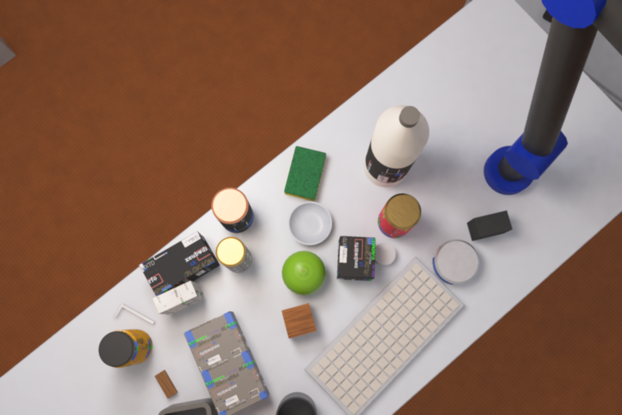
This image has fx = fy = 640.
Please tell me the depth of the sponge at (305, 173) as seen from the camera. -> roughly 124.8 centimetres
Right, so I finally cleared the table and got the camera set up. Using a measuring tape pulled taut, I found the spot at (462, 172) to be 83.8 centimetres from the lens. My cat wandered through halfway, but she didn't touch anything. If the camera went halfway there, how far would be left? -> 41.9 centimetres
